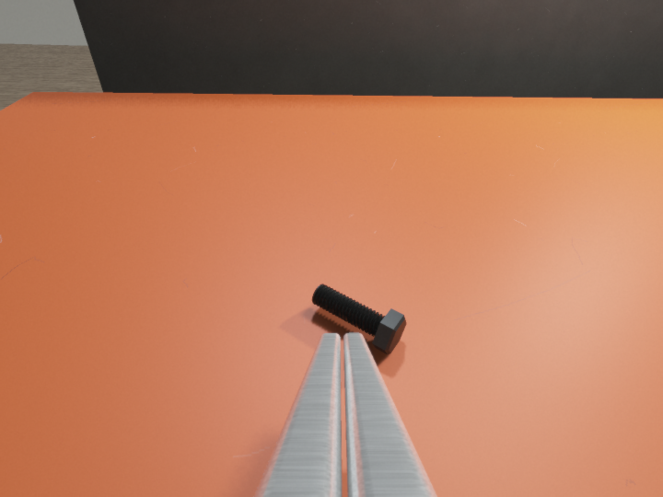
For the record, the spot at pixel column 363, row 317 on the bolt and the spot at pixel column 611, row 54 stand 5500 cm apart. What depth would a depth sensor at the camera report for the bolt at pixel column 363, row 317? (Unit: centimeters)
14.7 cm.
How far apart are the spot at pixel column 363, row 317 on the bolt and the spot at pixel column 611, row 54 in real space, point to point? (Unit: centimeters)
It looks closer to 72.2 cm, so I'd double-check that 5500 cm.
